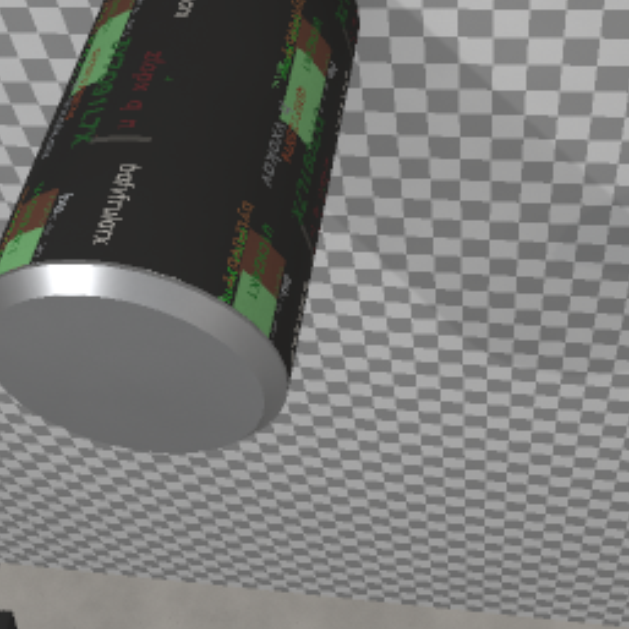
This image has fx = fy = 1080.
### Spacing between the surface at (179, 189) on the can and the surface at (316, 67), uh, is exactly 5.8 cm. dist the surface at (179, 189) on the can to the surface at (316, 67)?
5.8 cm

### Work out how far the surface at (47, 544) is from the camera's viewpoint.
62.2 cm

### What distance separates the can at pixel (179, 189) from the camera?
20.5 cm

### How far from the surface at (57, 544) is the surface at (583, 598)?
29.3 cm

